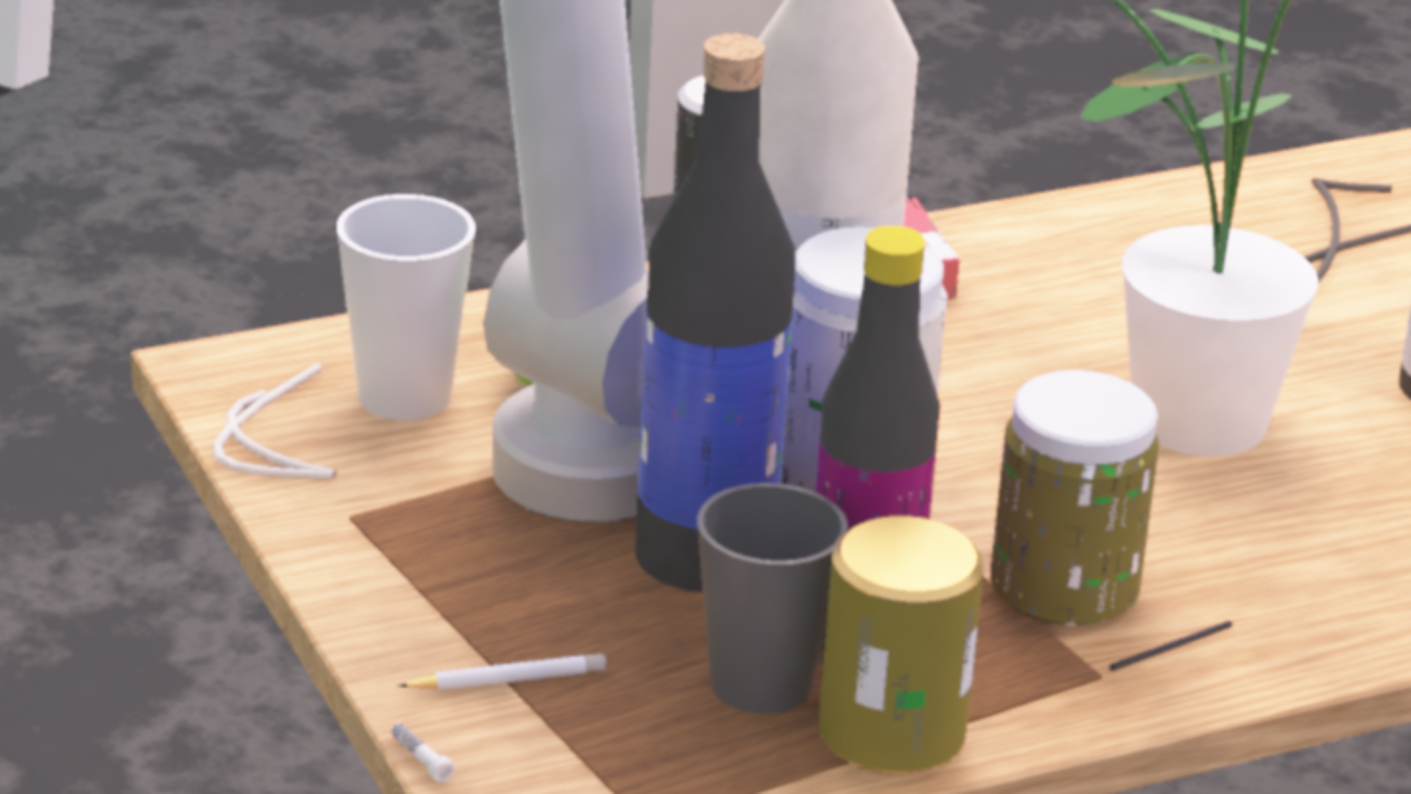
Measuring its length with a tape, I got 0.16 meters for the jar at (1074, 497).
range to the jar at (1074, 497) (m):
2.32
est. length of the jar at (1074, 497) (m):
0.16
